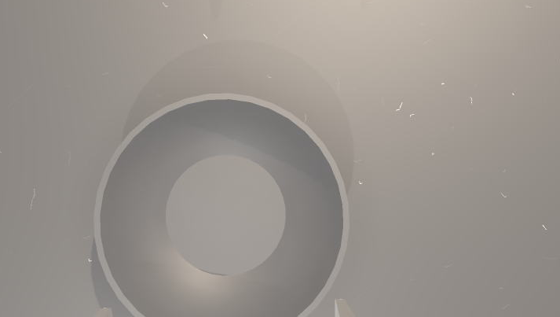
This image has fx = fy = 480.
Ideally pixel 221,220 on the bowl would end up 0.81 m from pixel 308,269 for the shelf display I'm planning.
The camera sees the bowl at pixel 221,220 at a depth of 0.262 m.
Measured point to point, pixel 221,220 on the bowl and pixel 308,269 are 0.054 m apart.
